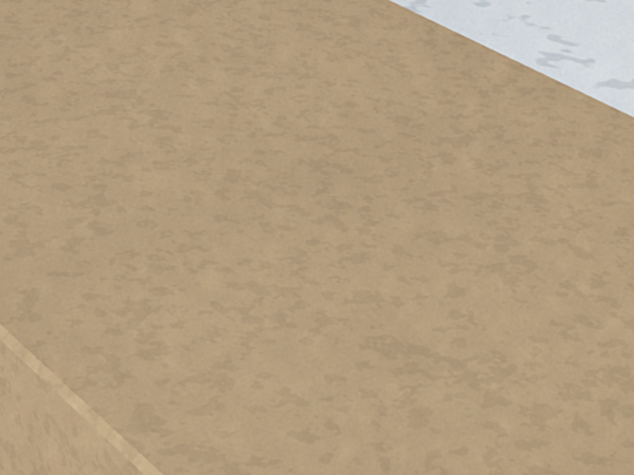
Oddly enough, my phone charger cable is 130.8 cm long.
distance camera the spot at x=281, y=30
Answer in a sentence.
That's 22.5 cm.

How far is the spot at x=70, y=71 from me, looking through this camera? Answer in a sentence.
That's 20.4 cm.

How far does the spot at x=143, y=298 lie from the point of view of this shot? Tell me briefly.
15.2 cm.

